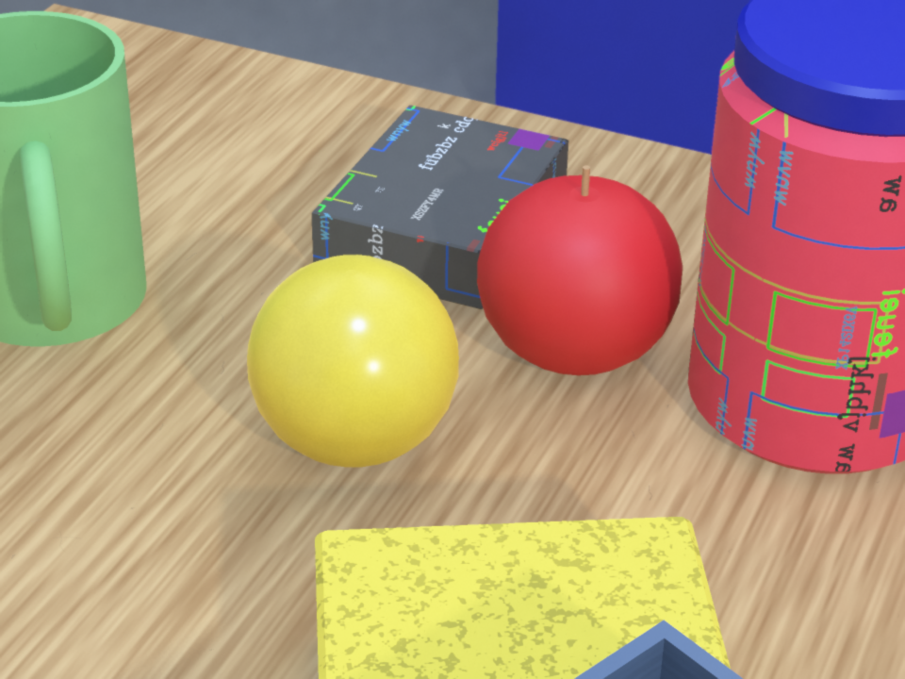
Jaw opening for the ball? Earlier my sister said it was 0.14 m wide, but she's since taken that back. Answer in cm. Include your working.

Depth ≈ 59.3 cm
Opposite edges: (247, 361), (458, 361)
Size in the image = 458 − 247 = 211 px
Focal length ≈ 1920 px
Physical size = depth × size in the image / focal length = 59.3 × 211 / 1920 = 6.5 cm
